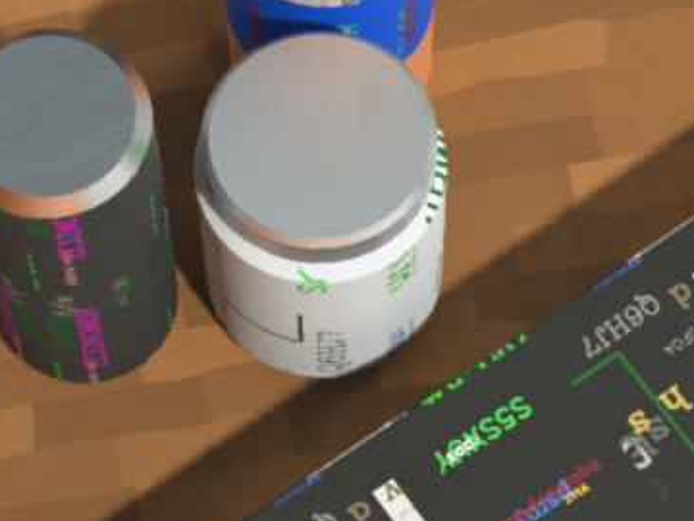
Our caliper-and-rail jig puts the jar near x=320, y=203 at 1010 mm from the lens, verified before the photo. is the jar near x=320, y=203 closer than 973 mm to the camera No
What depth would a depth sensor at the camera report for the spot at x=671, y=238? Roughly 1064 mm
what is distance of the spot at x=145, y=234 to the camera Roughly 1022 mm
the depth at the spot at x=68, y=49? Roughly 988 mm
